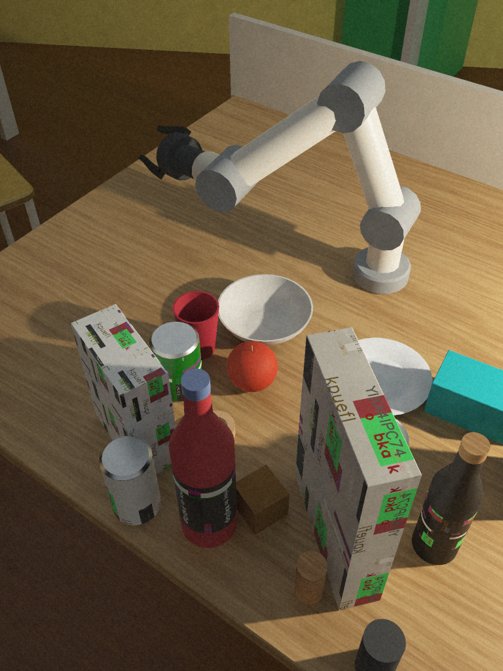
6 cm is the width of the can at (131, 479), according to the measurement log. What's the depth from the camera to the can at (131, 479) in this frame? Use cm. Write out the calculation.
Real span: about 6.0 cm (as stated)
Edges: (105, 485), (156, 475)
Span in pixels = sqrt((156 - 105)^2 + (485 - 475)^2) = 52 px
Focal length: about 680 px
Depth = focal length * real span / span in pixels = 680 * 6.0 / 52 = 78.5 cm
